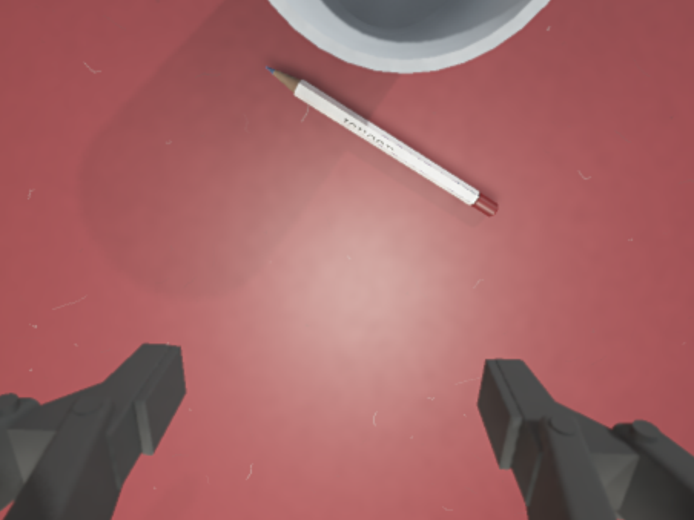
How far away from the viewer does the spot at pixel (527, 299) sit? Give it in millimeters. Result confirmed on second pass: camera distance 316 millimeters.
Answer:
316
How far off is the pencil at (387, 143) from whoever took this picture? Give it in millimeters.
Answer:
269
